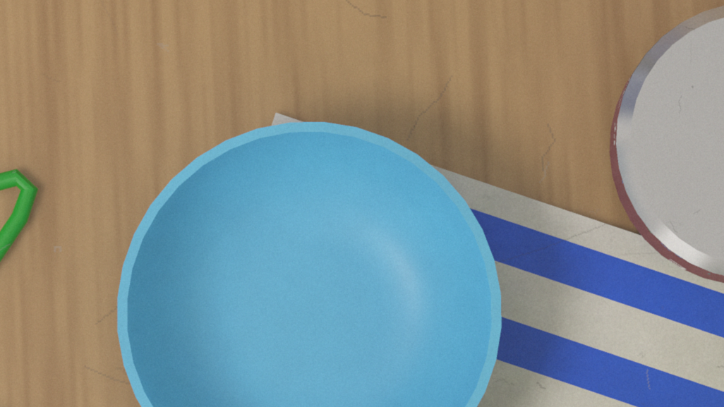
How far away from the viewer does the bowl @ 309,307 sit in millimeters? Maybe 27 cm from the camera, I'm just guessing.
1089 millimeters
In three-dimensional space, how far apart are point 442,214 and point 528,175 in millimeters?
40 millimeters
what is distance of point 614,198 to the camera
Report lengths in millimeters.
1098 millimeters
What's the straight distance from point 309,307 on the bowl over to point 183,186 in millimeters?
59 millimeters
